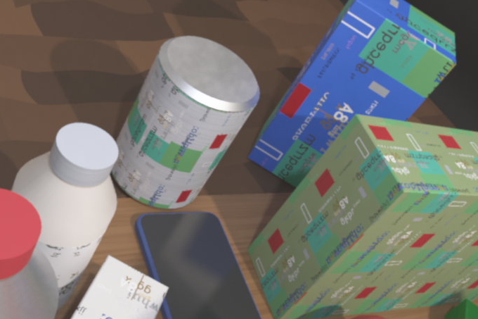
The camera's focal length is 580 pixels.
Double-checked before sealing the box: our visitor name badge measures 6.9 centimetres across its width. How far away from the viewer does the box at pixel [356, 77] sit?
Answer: 45.3 centimetres
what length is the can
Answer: 12.6 centimetres
